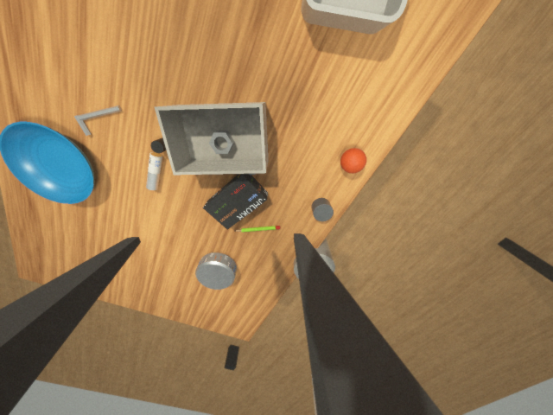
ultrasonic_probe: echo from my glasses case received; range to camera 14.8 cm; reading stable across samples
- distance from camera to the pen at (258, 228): 41.1 cm
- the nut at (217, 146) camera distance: 32.8 cm
